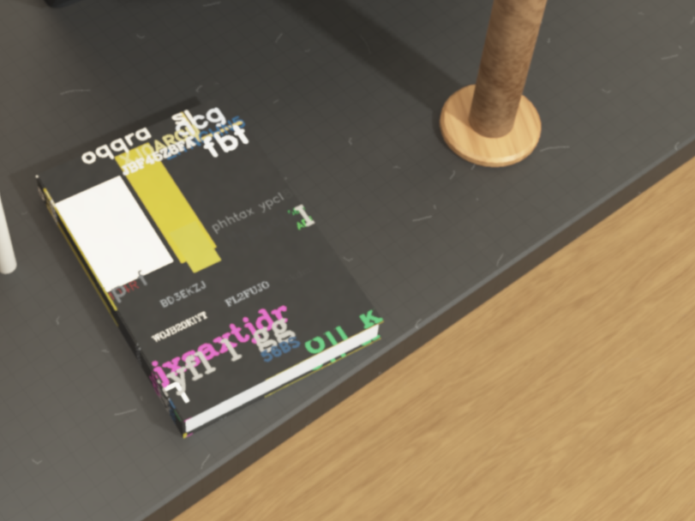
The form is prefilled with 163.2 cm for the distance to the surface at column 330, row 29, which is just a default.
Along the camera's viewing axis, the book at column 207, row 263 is 77.4 cm out.
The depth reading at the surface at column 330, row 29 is 89.7 cm.
